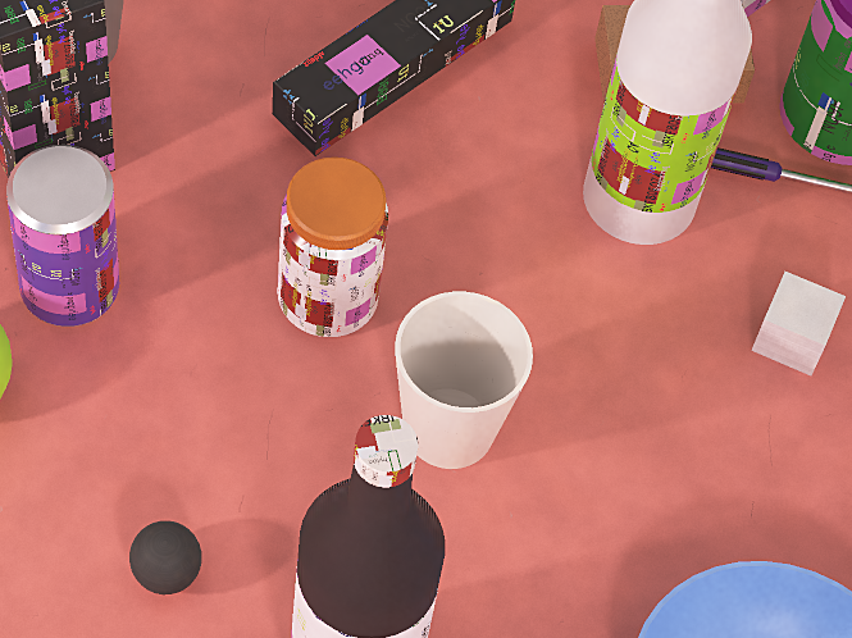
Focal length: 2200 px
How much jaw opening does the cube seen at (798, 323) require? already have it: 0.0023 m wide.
About 0.04 m, going by the photo. Is 0.0023 m a typo?
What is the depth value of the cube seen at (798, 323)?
About 1.38 m.
